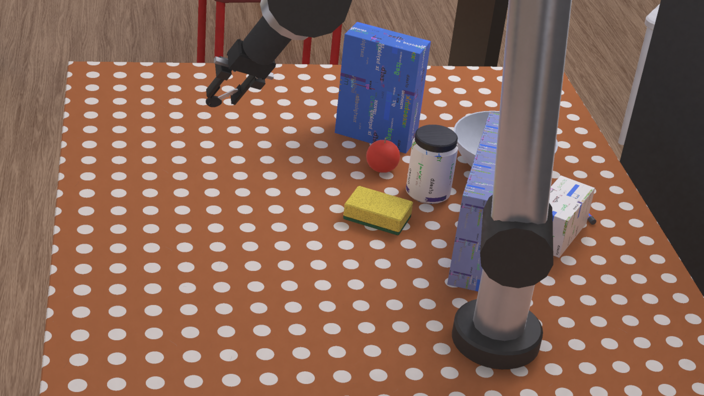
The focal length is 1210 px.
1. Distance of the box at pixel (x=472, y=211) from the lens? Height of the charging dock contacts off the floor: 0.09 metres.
Somewhere near 1.85 metres.
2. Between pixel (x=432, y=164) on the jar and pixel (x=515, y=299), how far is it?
Approximately 0.41 metres.
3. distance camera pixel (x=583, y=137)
Its depth is about 2.38 metres.
